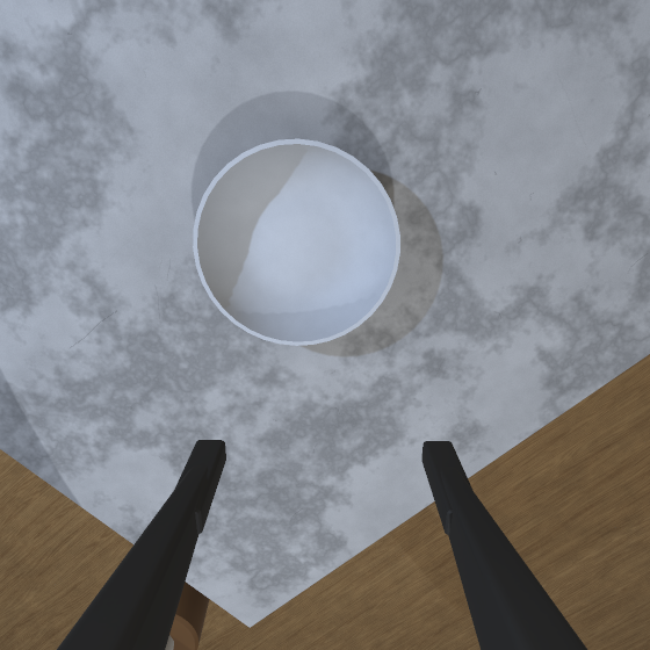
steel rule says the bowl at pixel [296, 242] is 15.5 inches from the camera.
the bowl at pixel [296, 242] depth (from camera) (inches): 15.5
